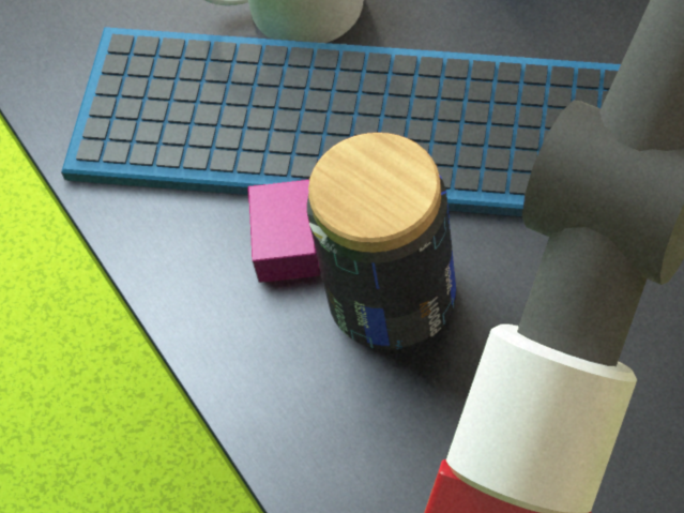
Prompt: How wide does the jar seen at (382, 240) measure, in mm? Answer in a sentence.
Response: The physical width of the jar seen at (382, 240) comes out to 83 mm.

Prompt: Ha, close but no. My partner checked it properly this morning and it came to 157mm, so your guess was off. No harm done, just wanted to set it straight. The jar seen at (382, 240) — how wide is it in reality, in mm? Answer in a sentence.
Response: The true width of the jar seen at (382, 240) is 157 mm.

